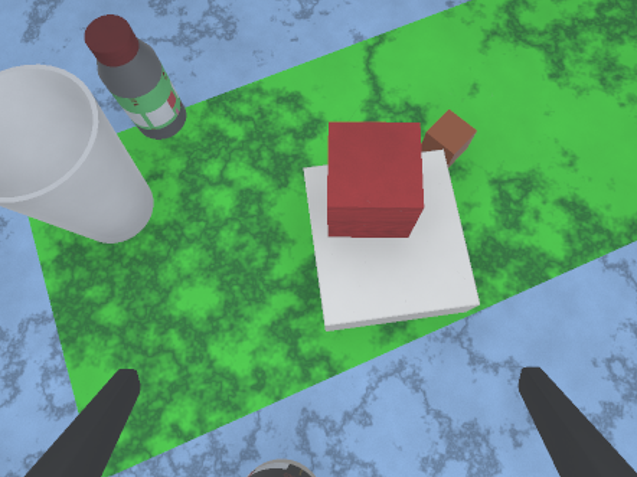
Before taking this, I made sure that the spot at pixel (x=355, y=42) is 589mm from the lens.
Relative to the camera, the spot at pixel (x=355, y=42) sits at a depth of 589mm.
